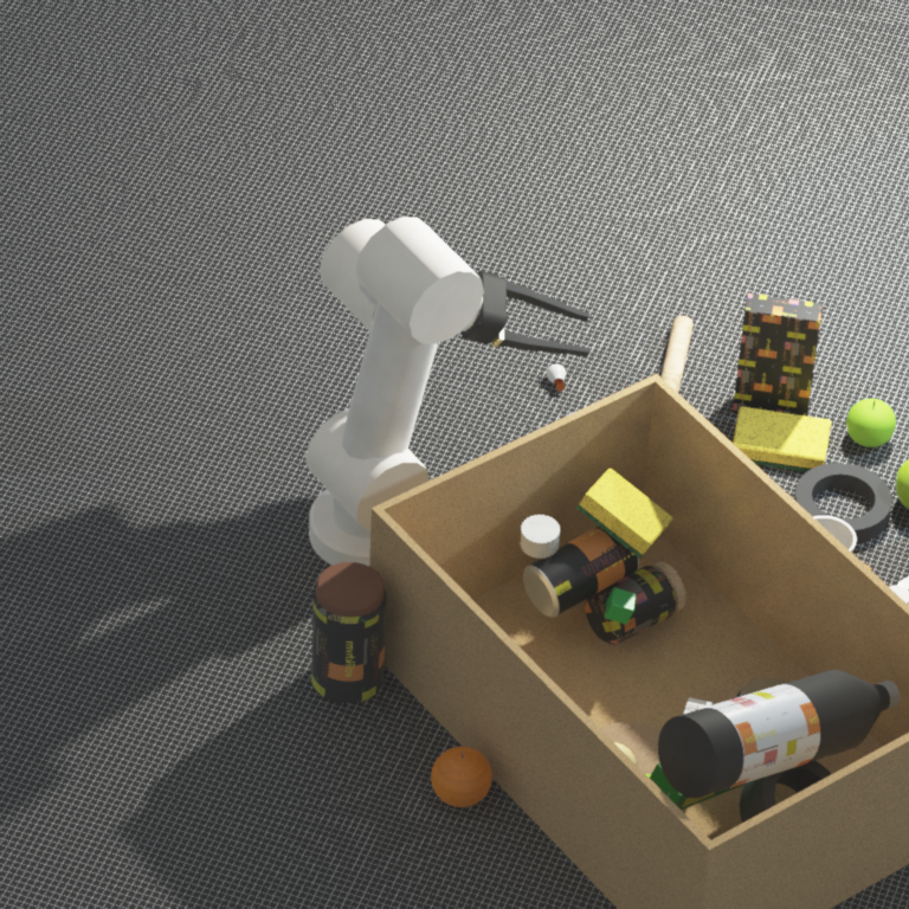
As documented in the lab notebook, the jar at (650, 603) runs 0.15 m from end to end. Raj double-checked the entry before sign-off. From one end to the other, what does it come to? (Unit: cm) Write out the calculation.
True span ≈ 15.0 cm (given)
Answer: 15.0 cm
